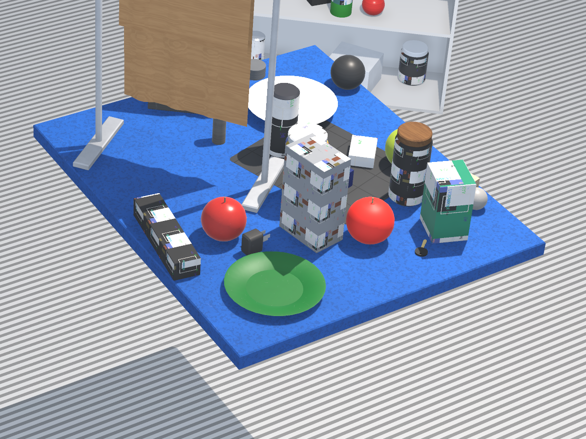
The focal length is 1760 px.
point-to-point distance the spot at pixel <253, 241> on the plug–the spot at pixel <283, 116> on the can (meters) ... 0.3
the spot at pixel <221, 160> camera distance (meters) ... 3.16
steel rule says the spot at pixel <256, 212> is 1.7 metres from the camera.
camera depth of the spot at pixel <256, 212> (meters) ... 1.7
